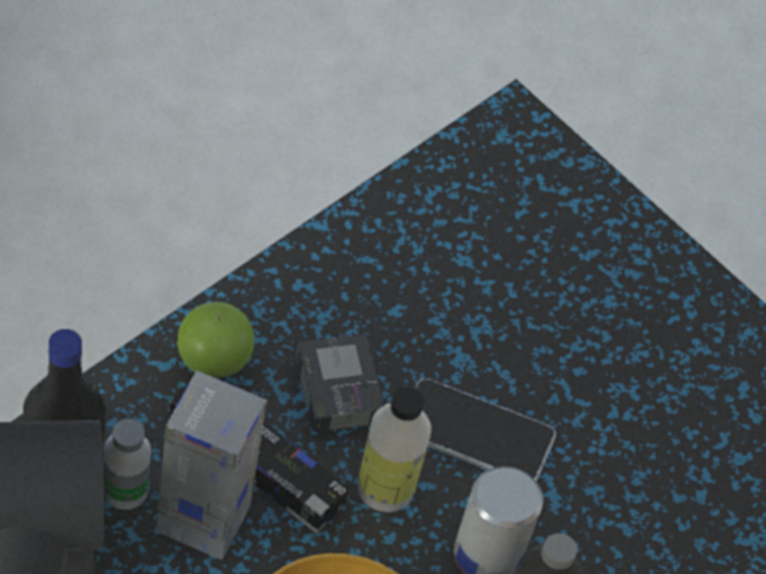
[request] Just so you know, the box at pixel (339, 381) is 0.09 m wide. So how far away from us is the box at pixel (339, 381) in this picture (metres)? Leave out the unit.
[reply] 2.98
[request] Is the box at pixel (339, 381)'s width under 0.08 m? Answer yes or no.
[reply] no
